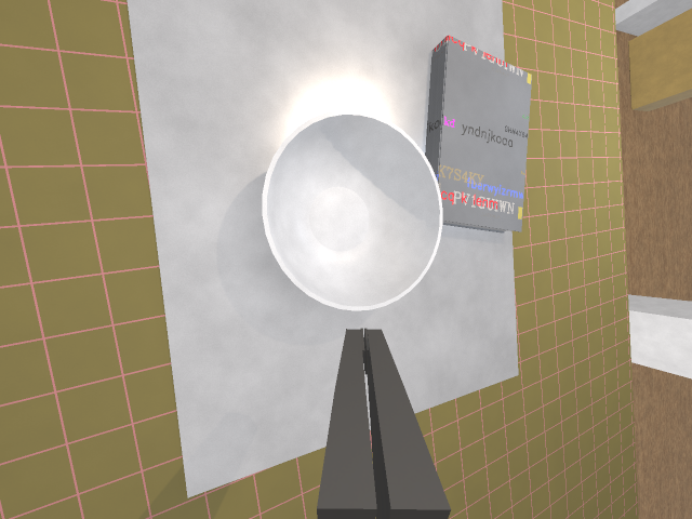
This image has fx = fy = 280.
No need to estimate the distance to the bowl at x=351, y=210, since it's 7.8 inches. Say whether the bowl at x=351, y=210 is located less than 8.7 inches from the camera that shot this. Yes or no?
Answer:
Yes.
